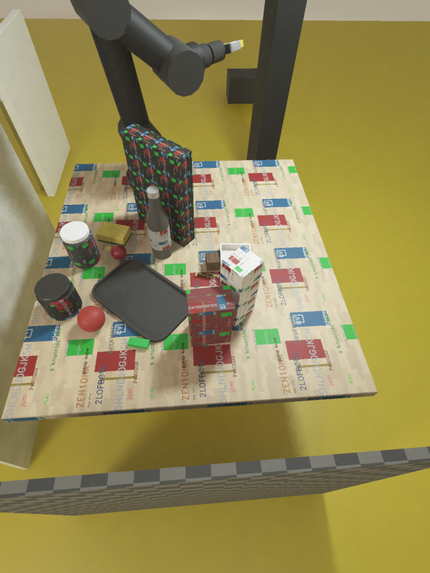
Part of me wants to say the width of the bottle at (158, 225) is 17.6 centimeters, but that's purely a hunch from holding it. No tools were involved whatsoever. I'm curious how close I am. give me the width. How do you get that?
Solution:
Depth ≈ 87.4 cm
Edges: (146, 224), (168, 221)
Size in the image = √((168 - 146)² + (224 - 221)²) = 22 px
Focal length ≈ 330 px
Actual size = depth · size in the image / focal length = 87.4 · 22 / 330 = 5.8 cm
